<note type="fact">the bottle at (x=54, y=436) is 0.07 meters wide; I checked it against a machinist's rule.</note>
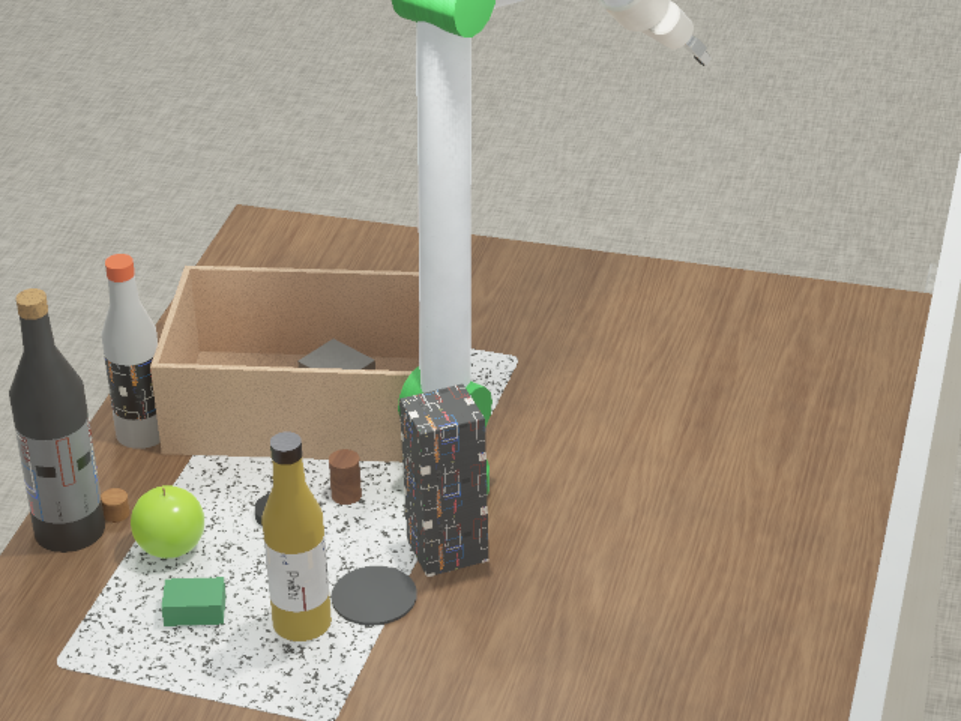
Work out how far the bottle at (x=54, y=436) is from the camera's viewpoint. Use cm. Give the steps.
True size: about 7.0 cm, as given
Edges: (15, 426), (88, 413)
Size in pixels = sqrt((88 - 15)^2 + (426 - 413)^2) = 74 px
Focal length: about 2260 px
Depth = focal length * true size / size in pixels = 2260 * 7.0 / 74 = 213.8 cm
